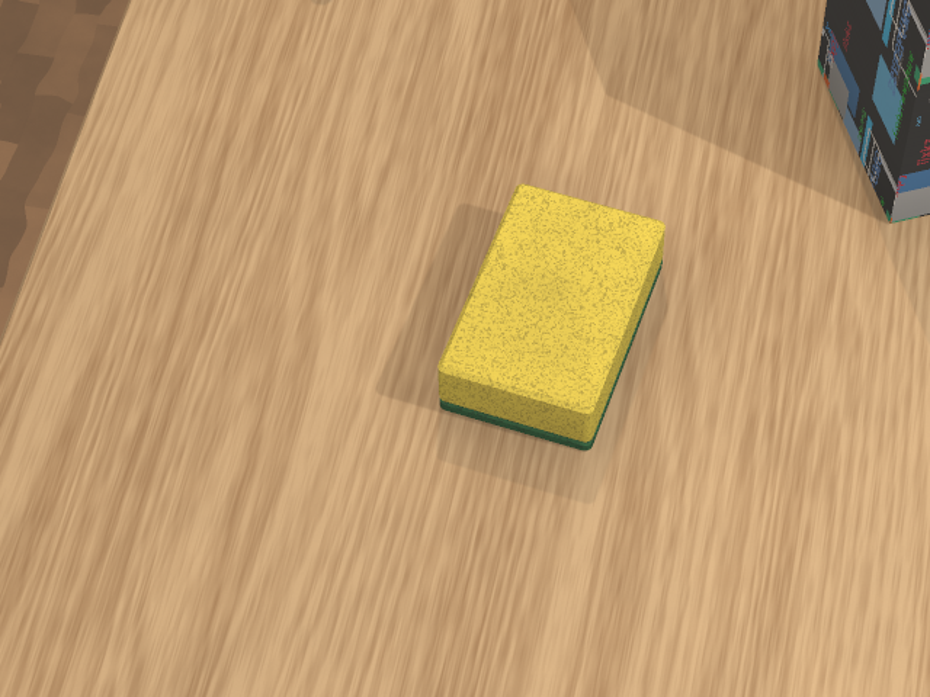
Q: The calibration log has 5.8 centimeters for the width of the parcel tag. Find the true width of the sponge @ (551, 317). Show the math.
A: Distance from the camera ≈ 102.2 cm
Edge pixels: (473, 284), (629, 345)
Apparent span = sqrt((629 - 473)^2 + (345 - 284)^2) = 168 px
Focal length ≈ 2450 px
Actual span = distance from the camera * apparent span / focal length = 102.2 * 168 / 2450 = 7.0 cm
